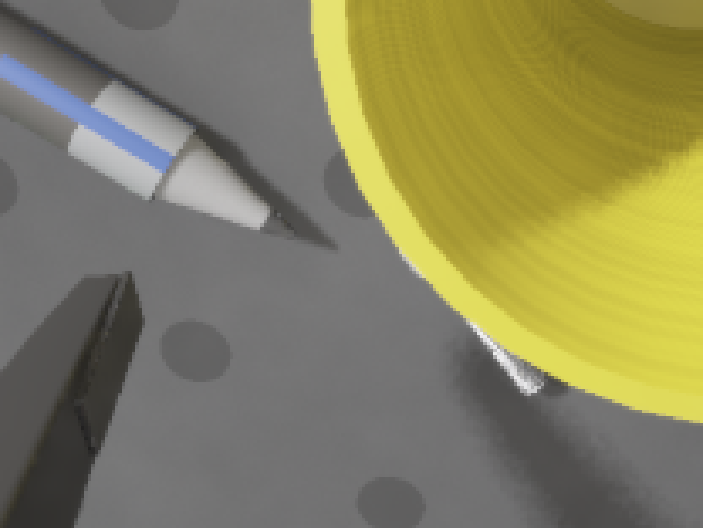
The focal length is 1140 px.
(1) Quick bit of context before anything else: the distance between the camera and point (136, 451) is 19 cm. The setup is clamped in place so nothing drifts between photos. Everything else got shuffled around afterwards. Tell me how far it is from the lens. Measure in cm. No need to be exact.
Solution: 19
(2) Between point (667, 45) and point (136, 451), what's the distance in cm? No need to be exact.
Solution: 11
